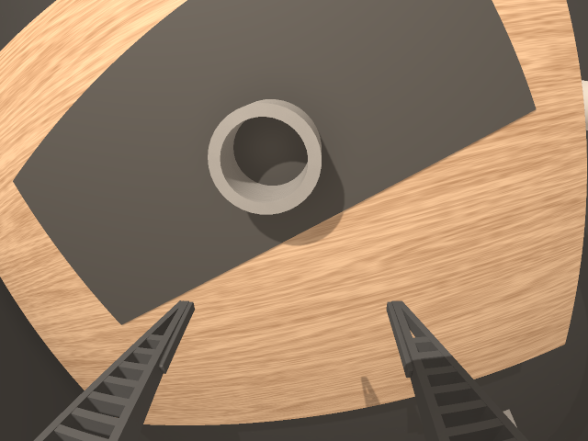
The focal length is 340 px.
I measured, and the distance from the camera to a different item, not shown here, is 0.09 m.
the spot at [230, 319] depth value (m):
0.42
